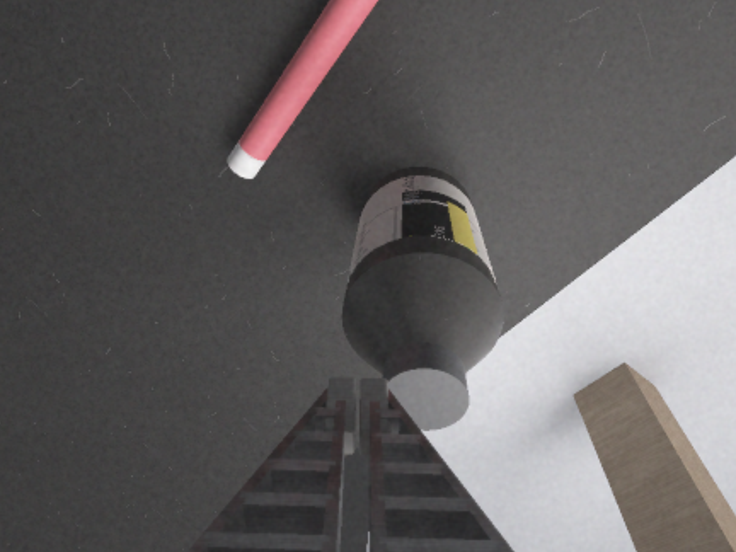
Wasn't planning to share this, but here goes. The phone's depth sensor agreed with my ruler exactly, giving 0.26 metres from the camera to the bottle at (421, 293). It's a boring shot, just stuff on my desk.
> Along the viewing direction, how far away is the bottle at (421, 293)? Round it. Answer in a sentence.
The camera sees the bottle at (421, 293) at a depth of 0.26 metres.
